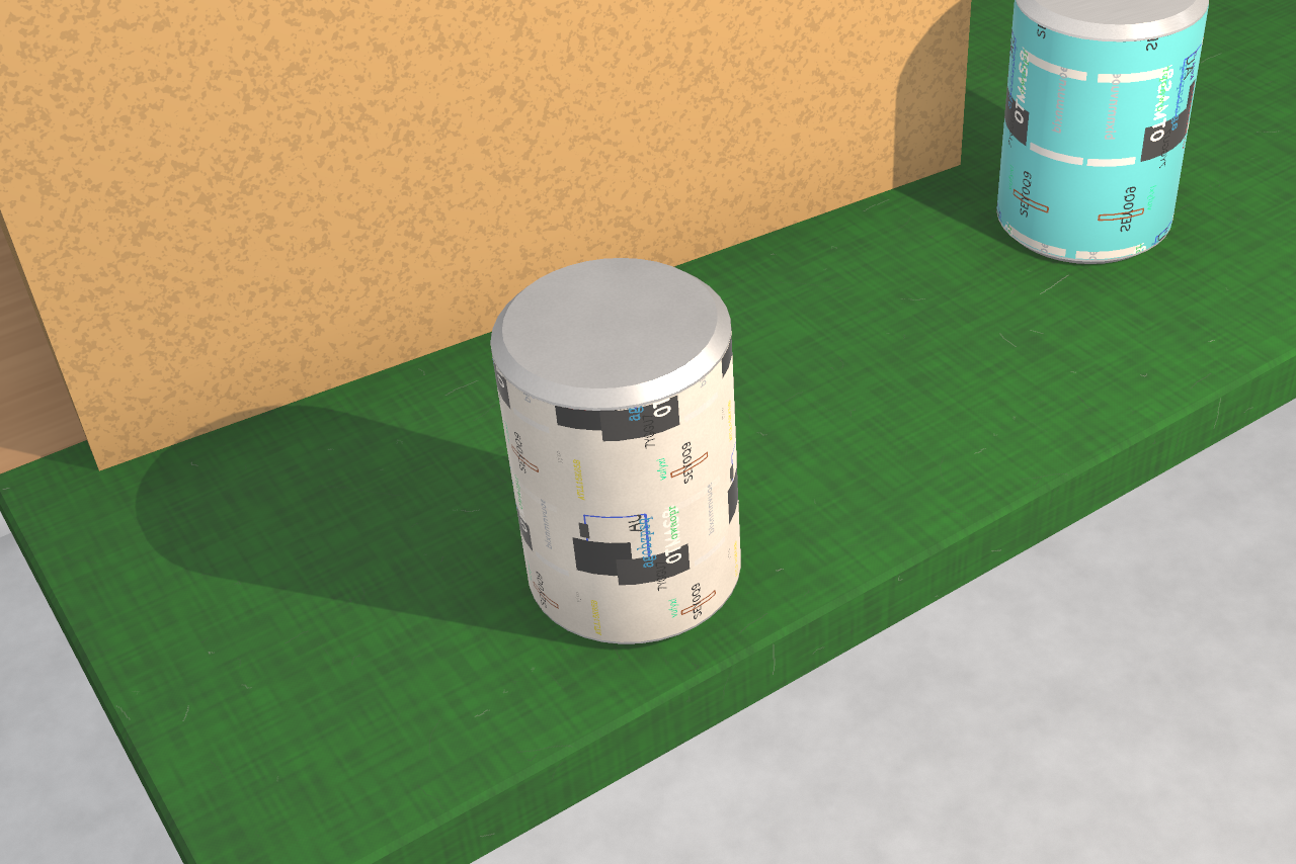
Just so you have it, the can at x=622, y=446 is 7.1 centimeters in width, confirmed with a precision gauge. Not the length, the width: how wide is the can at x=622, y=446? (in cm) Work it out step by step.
Actual size ≈ 7.1 cm (as stated)
No estimate is needed, so the answer is 7.1 cm.
